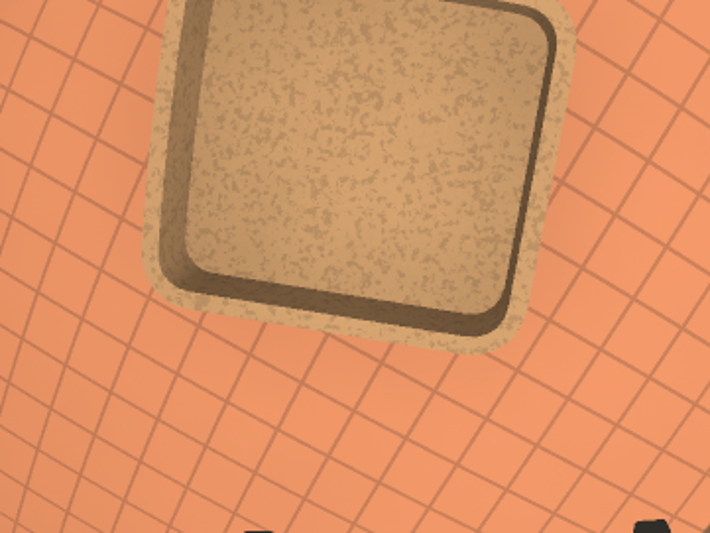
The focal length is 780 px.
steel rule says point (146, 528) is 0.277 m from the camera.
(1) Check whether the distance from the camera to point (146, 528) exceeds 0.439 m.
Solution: nope
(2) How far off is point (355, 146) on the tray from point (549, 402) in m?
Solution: 0.103 m
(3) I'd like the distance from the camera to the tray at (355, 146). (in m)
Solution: 0.232 m
